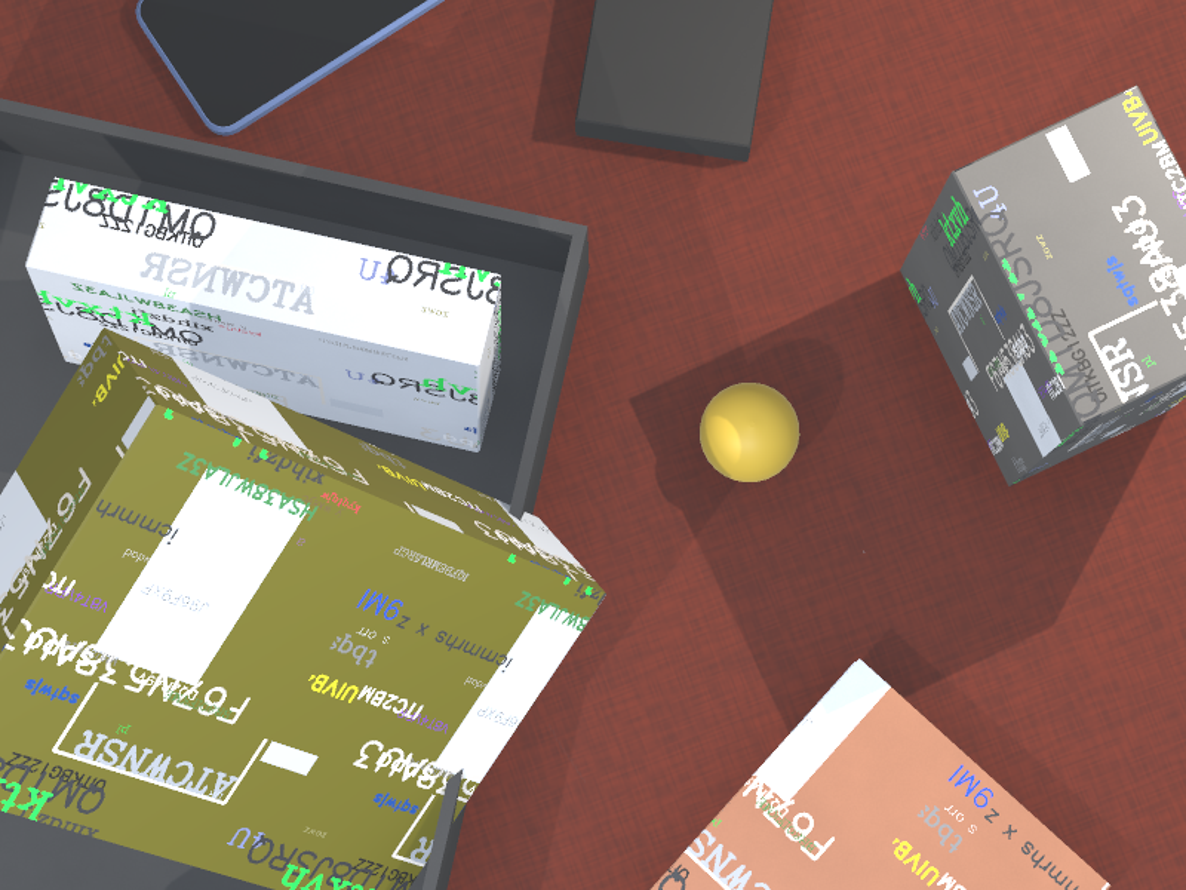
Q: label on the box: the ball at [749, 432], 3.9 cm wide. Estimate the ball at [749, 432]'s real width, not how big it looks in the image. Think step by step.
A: True span = 3.9 cm (from the question)
No estimate is needed, so the answer is 3.9 cm.
